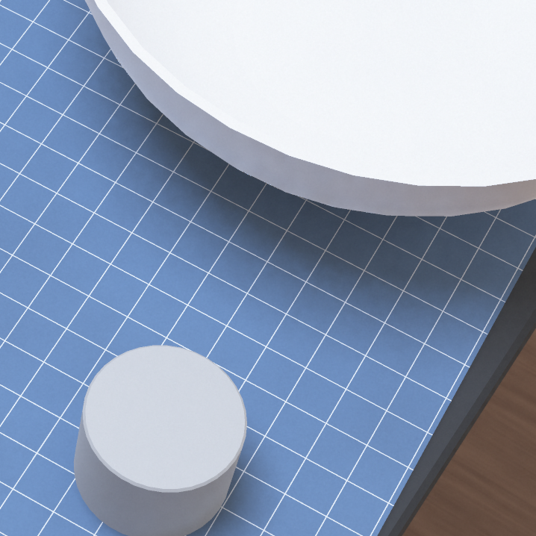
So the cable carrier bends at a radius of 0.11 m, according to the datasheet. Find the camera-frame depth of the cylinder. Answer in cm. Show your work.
Real size ≈ 4.0 cm
Edge pixels: (81, 417), (234, 467)
Size in pixels = sqrt((234 - 81)^2 + (467 - 417)^2) = 161 px
Focal length ≈ 2040 px
Distance from the camera = focal length * real size / size in pixels = 2040 * 4.0 / 161 = 50.7 cm
